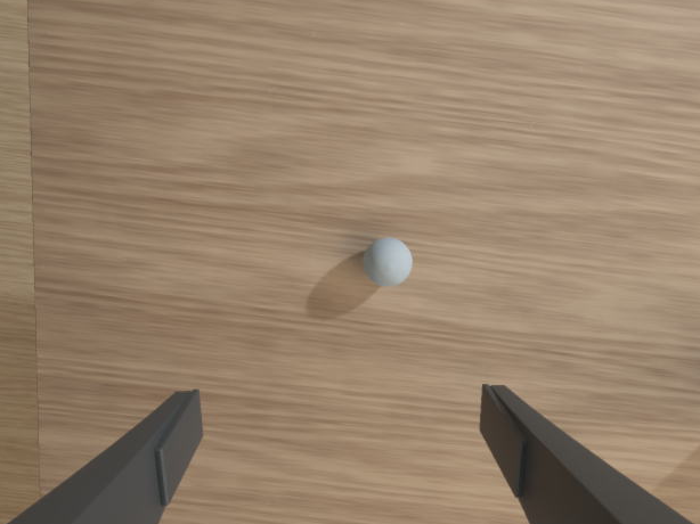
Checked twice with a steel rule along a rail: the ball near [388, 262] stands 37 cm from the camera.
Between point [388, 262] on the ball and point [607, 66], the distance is 26.2 cm.
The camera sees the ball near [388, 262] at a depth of 37 cm.
